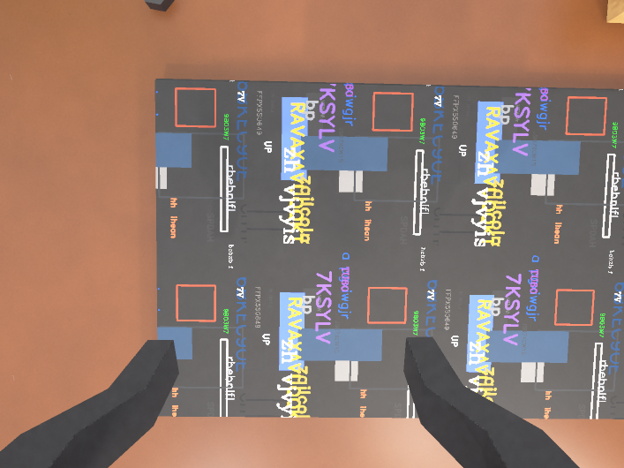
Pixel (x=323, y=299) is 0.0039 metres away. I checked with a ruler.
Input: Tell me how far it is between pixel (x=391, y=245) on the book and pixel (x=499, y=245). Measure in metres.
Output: 0.053 metres
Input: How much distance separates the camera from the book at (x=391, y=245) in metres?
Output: 0.184 metres
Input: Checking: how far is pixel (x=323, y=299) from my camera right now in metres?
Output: It looks closer to 0.185 metres, so I'd double-check that 0.0039 metres.
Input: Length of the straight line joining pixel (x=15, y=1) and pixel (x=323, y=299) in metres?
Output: 0.207 metres
